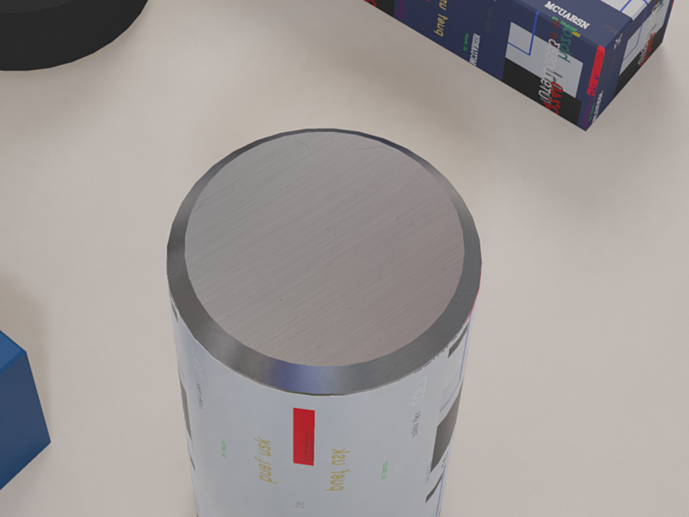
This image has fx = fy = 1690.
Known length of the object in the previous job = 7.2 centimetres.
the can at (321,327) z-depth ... 34 centimetres
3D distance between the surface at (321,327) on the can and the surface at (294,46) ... 21 centimetres
